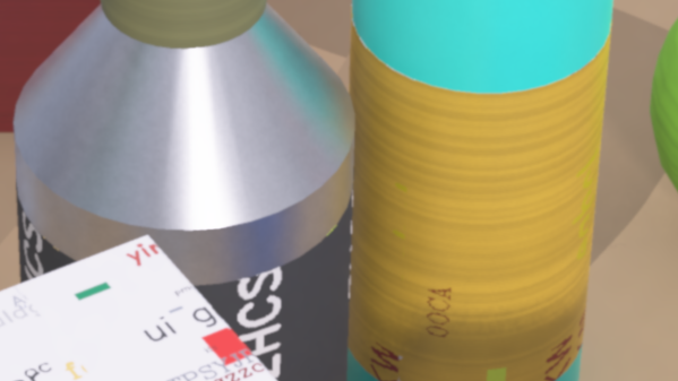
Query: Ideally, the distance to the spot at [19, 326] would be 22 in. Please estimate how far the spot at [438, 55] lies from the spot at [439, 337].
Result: 2.7 in.
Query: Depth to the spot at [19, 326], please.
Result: 20.6 in.
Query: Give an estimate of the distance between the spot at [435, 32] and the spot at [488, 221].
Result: 1.8 in.
